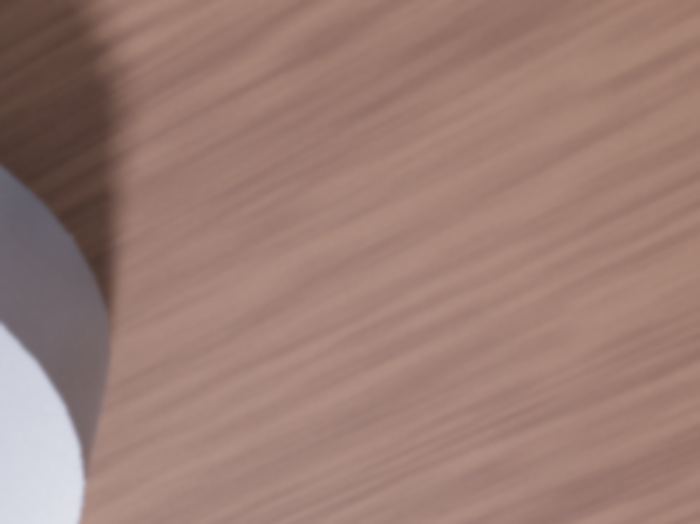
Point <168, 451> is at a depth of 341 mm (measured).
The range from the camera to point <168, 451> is 341 mm.
